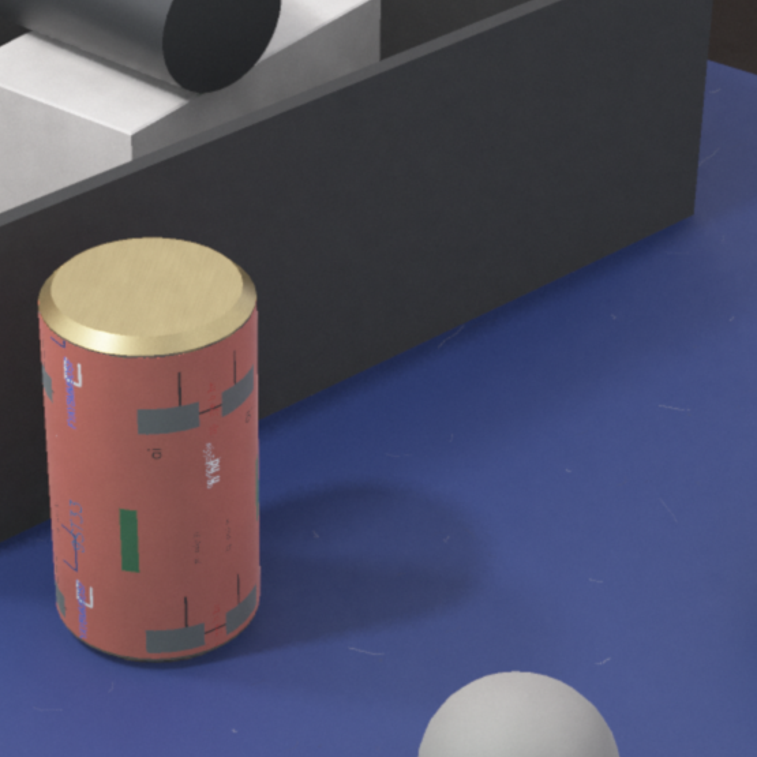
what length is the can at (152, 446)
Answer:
0.13 m
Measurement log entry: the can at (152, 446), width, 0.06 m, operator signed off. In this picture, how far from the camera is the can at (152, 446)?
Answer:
0.75 m
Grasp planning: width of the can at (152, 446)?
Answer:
0.06 m
